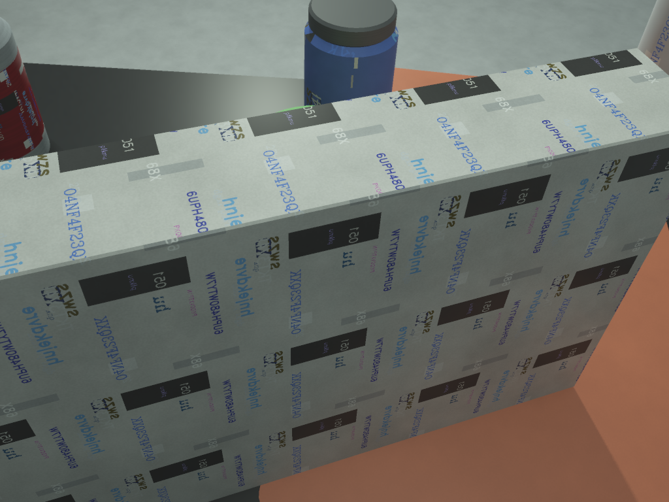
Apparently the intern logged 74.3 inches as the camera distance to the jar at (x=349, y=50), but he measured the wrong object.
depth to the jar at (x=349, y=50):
19.1 inches
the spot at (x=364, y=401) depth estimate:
13.1 inches
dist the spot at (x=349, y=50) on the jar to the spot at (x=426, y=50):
53 inches
